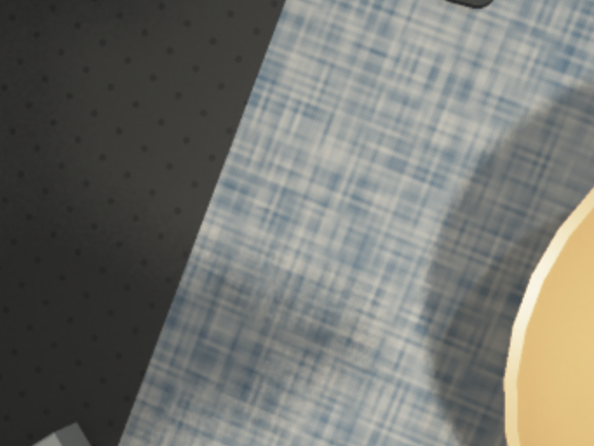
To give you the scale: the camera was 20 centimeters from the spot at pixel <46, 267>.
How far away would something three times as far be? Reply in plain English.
That comes to 60 centimeters.
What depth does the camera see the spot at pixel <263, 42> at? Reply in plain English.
The spot at pixel <263, 42> has a depth from the camera of 19.2 centimeters.
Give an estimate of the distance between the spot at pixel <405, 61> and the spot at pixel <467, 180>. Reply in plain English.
In the real scene, the spot at pixel <405, 61> and the spot at pixel <467, 180> are separated by 3.1 centimeters, point to point.
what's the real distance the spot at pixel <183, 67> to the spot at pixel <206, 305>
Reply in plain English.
From the spot at pixel <183, 67> to the spot at pixel <206, 305> it is 5.8 centimeters.
